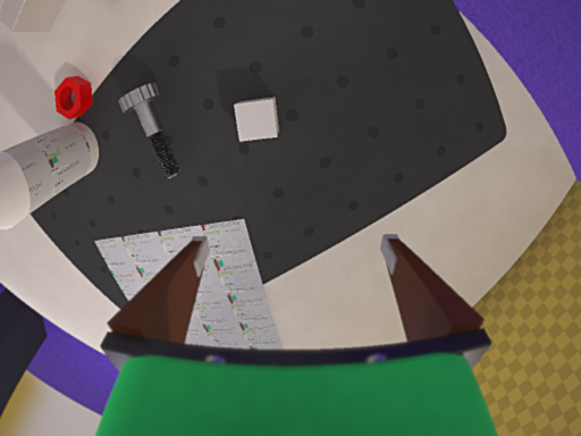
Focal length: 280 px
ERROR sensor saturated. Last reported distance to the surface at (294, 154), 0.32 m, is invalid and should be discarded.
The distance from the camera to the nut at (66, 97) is 0.2 m.
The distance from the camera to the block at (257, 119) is 0.2 m.
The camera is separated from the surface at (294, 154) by 0.25 m.
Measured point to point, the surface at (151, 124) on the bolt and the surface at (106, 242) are 0.18 m apart.
